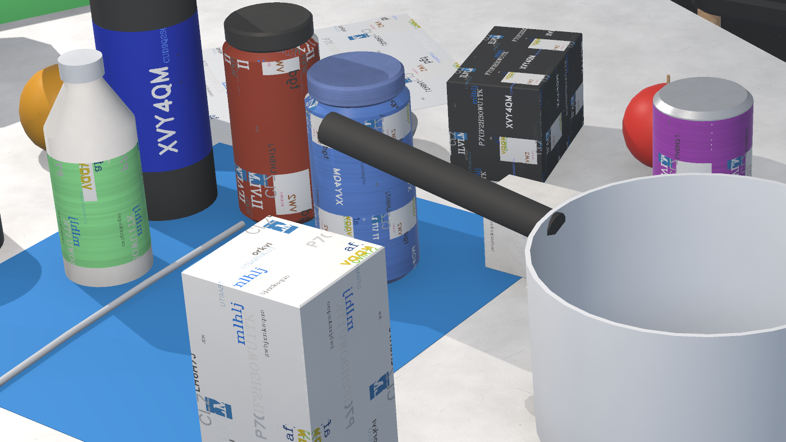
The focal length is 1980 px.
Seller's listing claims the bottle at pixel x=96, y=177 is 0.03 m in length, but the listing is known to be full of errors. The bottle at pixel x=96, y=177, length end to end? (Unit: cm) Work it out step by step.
Depth ≈ 135.6 cm
Edge pixels: (79, 49), (111, 286)
Size in pixels = √((111 − 79)² + (286 − 49)²) = 239 px
Real size = depth × size in pixels / focal length = 135.6 × 239 / 1980 = 16.4 cm
